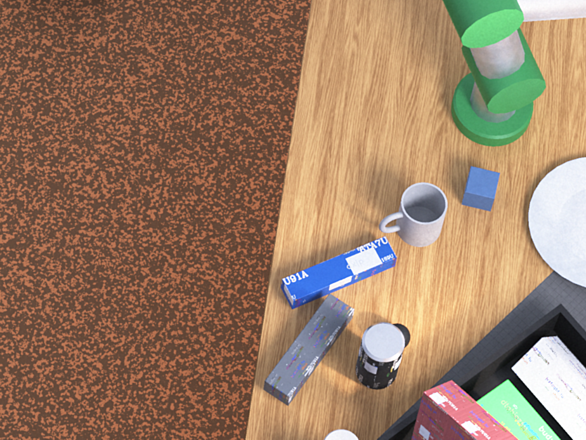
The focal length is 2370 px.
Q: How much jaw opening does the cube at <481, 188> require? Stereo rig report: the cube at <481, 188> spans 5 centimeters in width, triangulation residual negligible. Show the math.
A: True size ≈ 5.0 cm (given)
No estimate is needed, so the answer is 5.0 cm.
